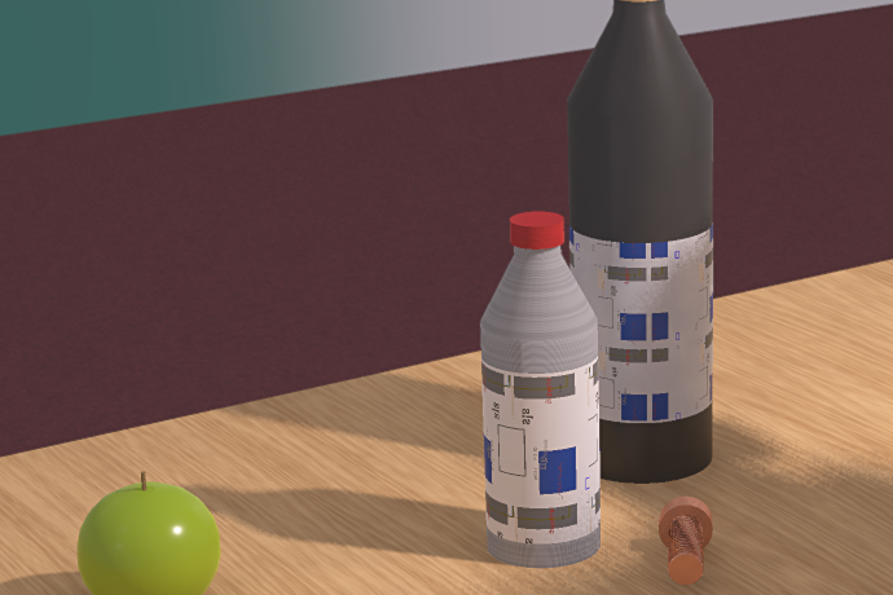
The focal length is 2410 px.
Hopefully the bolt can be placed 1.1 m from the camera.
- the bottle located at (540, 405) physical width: 0.06 m
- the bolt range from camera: 1.35 m
